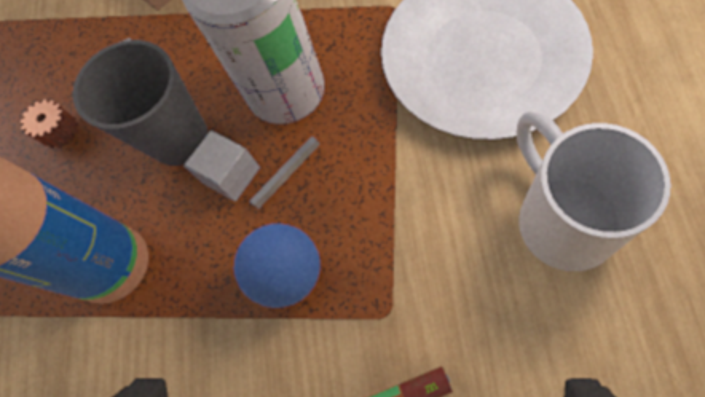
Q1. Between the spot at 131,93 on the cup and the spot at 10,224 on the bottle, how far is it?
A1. 0.159 metres

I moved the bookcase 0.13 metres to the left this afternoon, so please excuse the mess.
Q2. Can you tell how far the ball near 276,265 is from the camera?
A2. 0.312 metres

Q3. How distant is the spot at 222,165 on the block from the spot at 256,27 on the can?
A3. 0.105 metres

